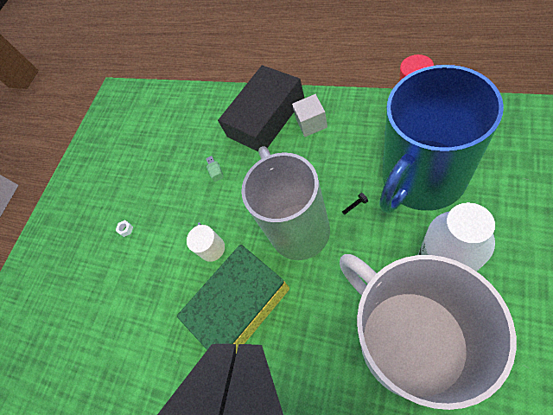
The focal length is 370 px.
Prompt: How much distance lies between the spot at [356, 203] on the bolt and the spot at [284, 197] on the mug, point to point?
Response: It's about 7.6 centimetres.

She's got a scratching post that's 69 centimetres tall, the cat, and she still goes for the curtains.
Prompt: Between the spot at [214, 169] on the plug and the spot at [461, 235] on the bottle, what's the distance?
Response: approx 28.2 centimetres

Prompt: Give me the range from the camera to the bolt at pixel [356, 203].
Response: Close to 38.6 centimetres.

